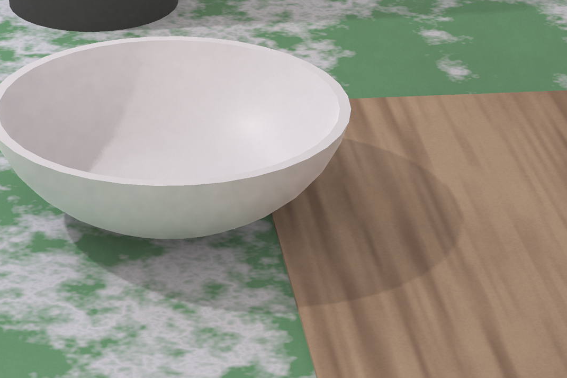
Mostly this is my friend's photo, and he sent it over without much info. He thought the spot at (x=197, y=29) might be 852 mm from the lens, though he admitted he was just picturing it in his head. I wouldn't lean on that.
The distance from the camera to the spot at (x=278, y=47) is 625 mm.
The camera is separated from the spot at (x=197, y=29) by 638 mm.
